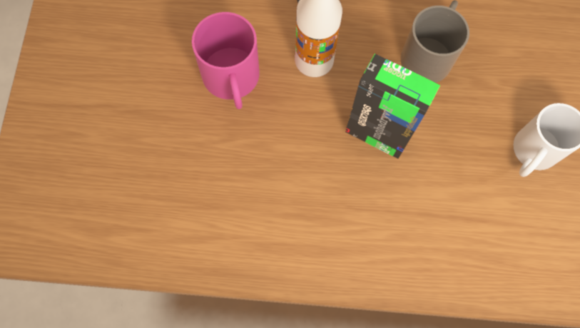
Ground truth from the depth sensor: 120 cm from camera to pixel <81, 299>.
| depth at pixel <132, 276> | 66 cm |
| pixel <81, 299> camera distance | 120 cm |
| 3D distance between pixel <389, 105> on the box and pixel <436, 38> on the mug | 21 cm |
